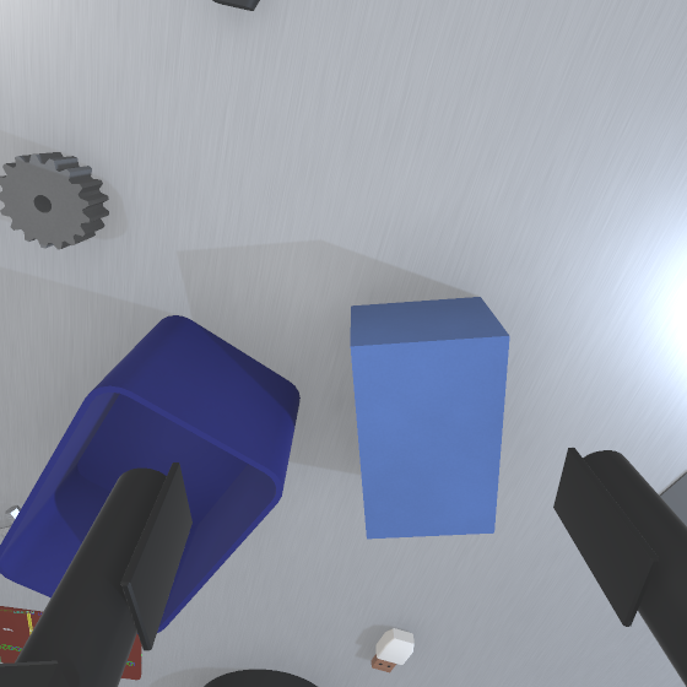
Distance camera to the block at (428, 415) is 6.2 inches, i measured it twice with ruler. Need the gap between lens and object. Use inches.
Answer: 6.2 inches.
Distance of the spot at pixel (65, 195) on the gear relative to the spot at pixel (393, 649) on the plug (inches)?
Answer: 10.7 inches.
